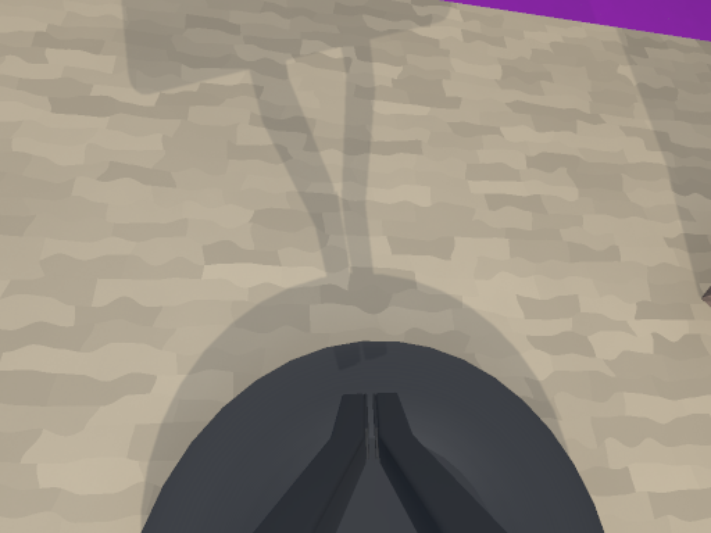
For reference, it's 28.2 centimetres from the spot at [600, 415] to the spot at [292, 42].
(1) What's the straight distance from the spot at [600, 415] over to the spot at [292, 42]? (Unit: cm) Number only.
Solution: 28.2
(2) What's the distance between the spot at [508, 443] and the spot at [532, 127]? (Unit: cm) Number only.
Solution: 20
